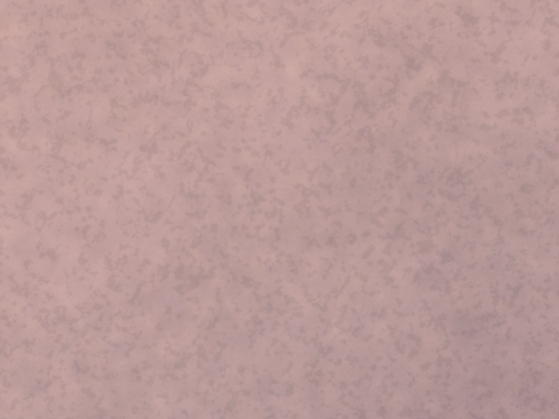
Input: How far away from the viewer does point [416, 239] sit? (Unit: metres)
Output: About 0.885 m.
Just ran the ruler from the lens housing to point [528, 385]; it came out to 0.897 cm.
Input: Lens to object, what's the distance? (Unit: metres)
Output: 0.897 cm can't be right. It looks like about 0.897 m.
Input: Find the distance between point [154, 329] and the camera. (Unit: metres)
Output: About 0.882 m.
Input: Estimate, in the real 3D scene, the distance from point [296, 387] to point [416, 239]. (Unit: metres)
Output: About 0.036 m.
